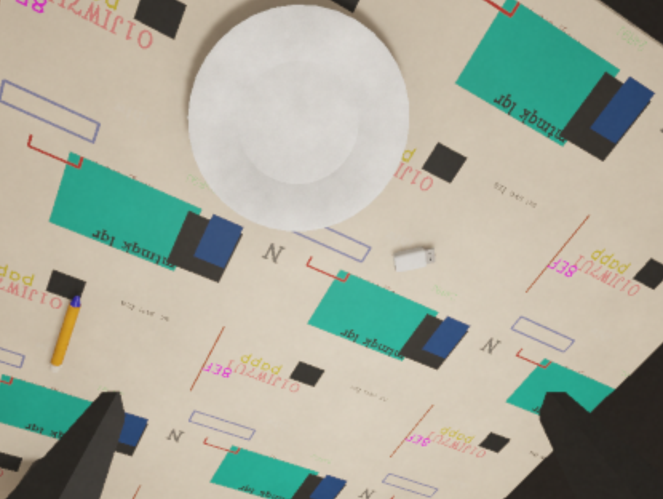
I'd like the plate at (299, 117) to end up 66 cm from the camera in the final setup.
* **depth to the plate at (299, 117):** 38 cm.
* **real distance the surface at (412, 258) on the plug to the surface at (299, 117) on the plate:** 16 cm.
